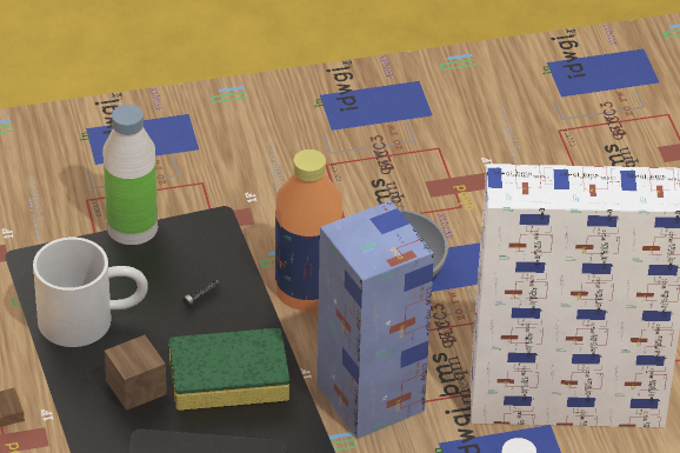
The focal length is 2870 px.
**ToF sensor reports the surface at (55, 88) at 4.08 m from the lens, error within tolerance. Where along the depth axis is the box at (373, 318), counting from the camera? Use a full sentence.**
The distance from the camera to the box at (373, 318) is 2.56 m.

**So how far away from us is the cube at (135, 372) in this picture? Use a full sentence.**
The camera sees the cube at (135, 372) at a depth of 2.66 m.

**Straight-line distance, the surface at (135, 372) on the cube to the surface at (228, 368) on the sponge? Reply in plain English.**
Straight-line distance, the surface at (135, 372) on the cube to the surface at (228, 368) on the sponge: 0.09 m.

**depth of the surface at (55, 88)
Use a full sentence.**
In camera coordinates, the surface at (55, 88) has a depth of 4.08 m.

